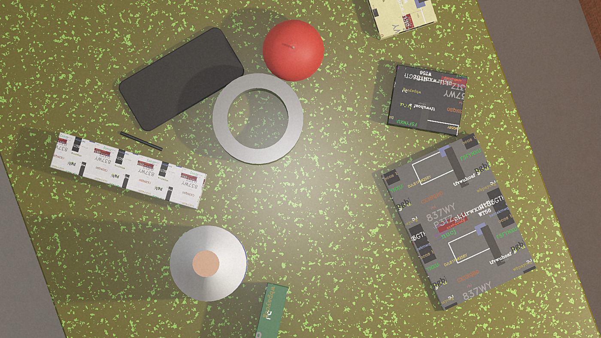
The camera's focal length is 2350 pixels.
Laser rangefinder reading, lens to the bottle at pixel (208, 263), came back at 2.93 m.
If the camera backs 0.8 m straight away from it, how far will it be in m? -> 3.73 m.
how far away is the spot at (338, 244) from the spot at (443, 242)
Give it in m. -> 0.15 m.
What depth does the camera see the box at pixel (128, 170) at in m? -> 3.24 m.
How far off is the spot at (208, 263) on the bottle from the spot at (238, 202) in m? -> 0.36 m.
